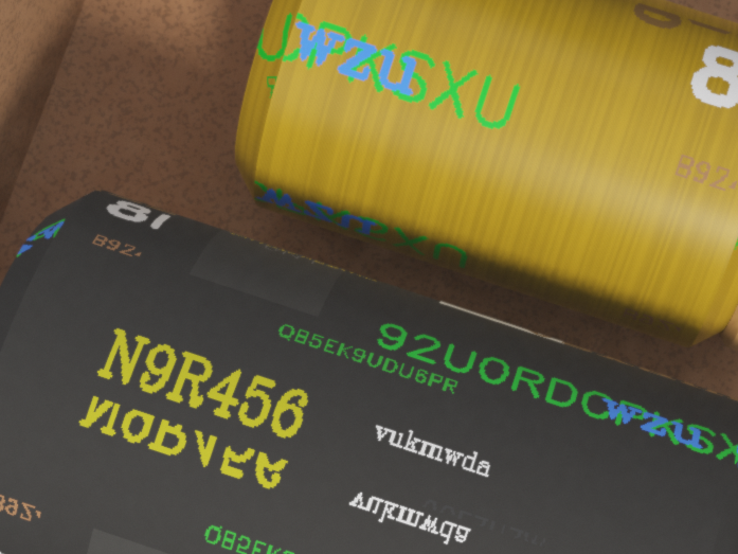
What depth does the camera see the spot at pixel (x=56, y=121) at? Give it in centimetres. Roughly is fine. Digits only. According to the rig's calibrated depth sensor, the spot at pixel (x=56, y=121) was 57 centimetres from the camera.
57
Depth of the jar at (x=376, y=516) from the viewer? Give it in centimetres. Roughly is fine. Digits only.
45
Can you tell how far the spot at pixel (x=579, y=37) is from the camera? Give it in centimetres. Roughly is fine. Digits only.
50
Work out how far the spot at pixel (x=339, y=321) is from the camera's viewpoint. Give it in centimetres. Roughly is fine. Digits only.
47
